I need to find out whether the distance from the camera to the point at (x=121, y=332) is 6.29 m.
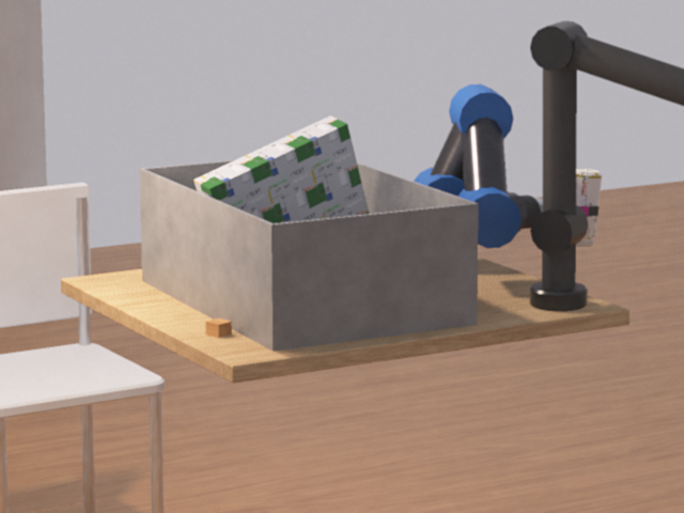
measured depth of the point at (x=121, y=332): 7.6 m
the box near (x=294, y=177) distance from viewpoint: 4.29 m
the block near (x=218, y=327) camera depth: 4.08 m
